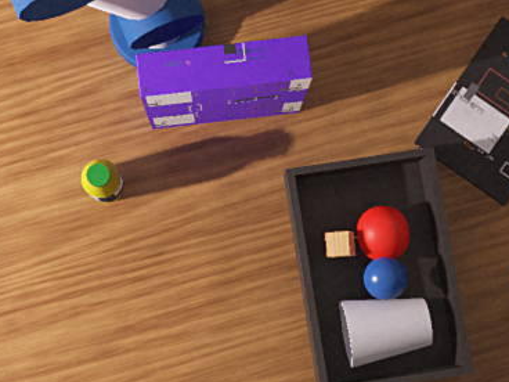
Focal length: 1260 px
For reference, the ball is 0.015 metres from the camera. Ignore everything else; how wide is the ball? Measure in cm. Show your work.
0.015 metres can't be right, so I'll go by the picture.
Depth ≈ 164.6 cm
Edges: (364, 278), (405, 278)
Span in pixels = 405 - 364 = 41 px
Physical span = depth · span in pixels / focal length = 164.6 · 41 / 1260 = 5.4 cm
